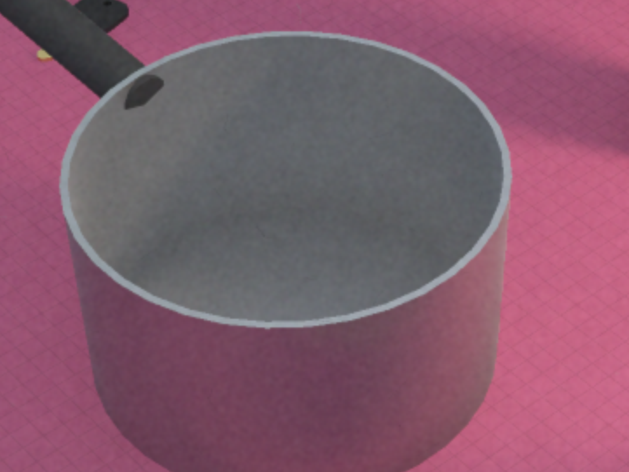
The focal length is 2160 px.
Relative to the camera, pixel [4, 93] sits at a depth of 40 inches.
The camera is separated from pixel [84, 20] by 35 inches.
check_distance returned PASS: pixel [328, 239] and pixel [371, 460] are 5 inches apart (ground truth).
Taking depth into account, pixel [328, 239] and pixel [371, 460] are 5 inches apart.
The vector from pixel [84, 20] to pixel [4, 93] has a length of 5 inches.
